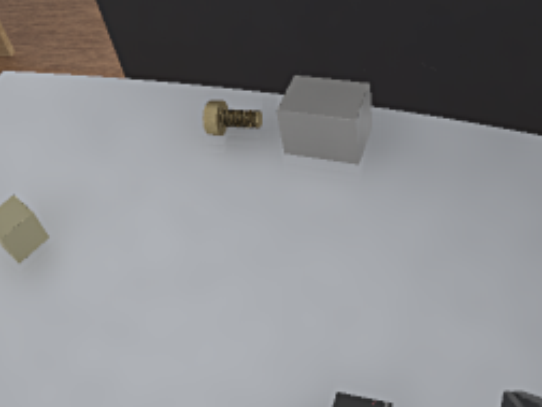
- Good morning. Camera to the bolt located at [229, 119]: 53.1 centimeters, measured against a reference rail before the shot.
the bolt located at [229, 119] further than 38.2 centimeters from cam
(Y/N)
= Y
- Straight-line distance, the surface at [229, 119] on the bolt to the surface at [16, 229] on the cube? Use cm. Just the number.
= 19.8
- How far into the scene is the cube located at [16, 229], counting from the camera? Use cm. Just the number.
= 46.7
